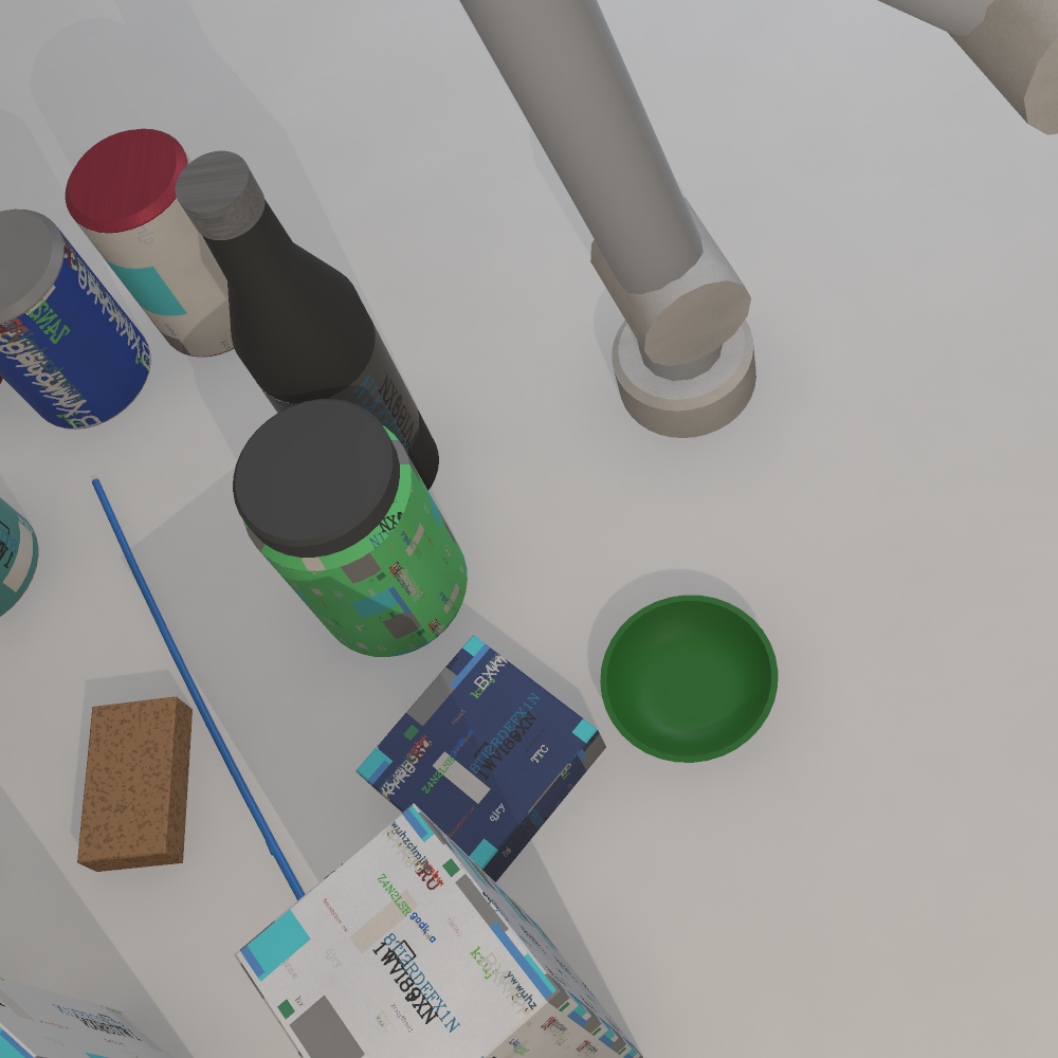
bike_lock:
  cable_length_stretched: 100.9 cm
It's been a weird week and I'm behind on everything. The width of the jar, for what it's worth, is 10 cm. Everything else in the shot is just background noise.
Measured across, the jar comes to 10 cm.
